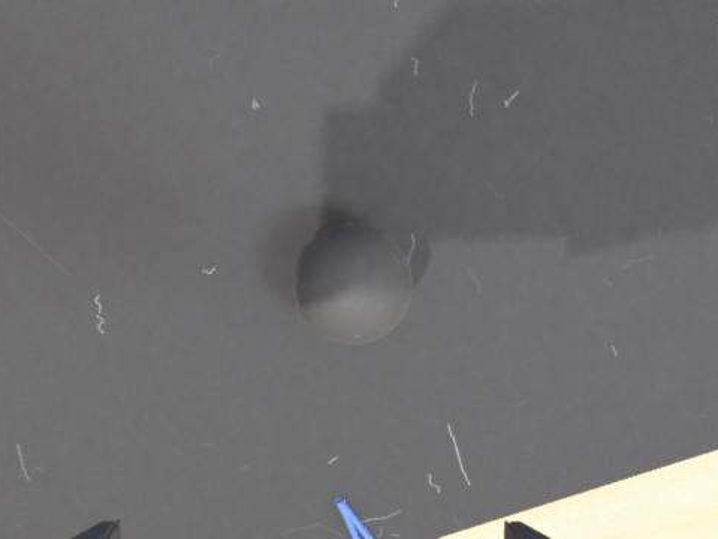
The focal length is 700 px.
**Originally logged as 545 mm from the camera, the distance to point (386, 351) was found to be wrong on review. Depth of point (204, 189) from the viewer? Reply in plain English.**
Close to 249 mm.

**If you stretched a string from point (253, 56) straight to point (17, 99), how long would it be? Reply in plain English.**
Estimated: 80 mm.

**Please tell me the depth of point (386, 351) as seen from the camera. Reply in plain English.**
The depth is 286 mm.

